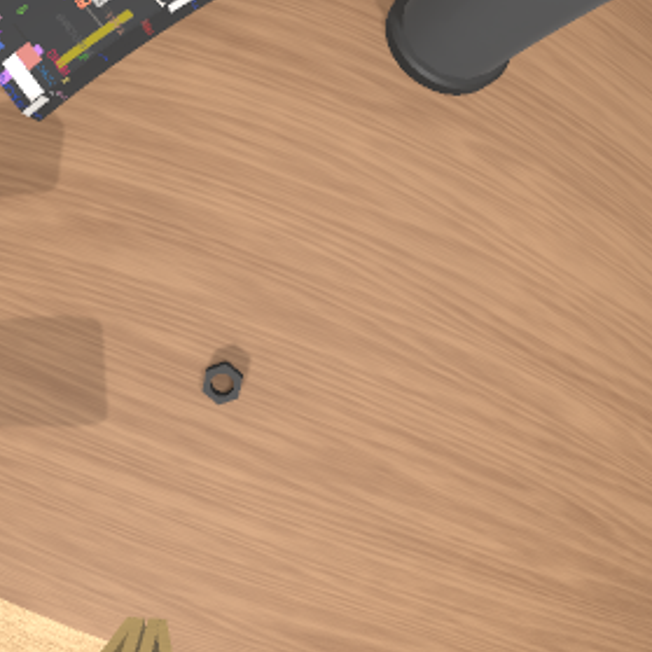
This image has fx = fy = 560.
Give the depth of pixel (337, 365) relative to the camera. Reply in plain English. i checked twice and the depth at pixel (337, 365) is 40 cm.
It's 40 cm.
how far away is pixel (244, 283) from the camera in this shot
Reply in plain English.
The camera is 38.4 cm from pixel (244, 283).
